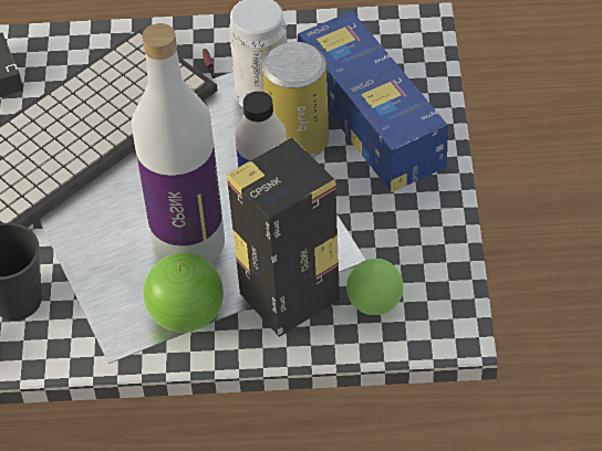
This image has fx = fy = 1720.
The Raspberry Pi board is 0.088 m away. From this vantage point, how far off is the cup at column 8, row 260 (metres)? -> 1.74 m
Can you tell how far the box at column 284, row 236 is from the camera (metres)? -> 1.6 m
